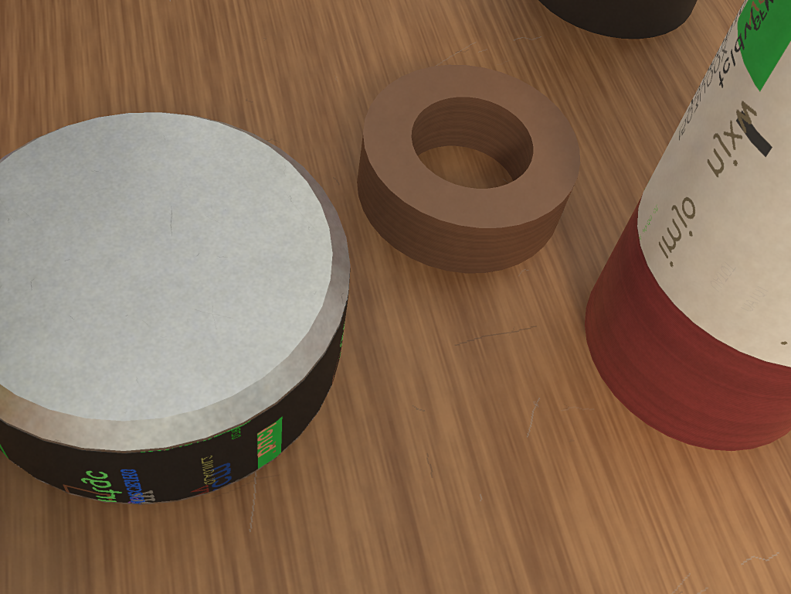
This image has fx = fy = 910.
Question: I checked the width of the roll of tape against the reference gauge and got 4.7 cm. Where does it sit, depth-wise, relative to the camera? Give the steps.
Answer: Physical span ≈ 4.7 cm, as given
Opposite edges: (360, 154), (574, 184)
Apparent span = √((574 − 360)² + (184 − 154)²) = 216 px
Depth = focal length × physical span ÷ apparent span = 910 × 4.7 ÷ 216 = 19.8 cm
